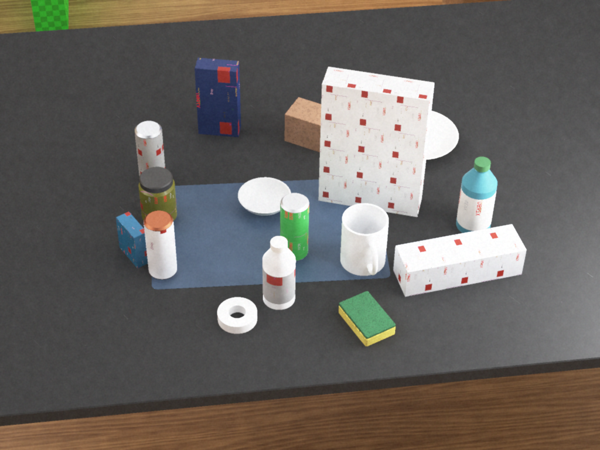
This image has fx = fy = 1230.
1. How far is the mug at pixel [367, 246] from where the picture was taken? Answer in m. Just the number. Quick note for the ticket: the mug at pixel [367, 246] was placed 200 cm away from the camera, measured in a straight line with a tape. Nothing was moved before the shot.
2
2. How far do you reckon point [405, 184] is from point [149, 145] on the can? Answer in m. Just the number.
0.45
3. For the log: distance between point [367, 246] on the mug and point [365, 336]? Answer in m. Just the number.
0.16
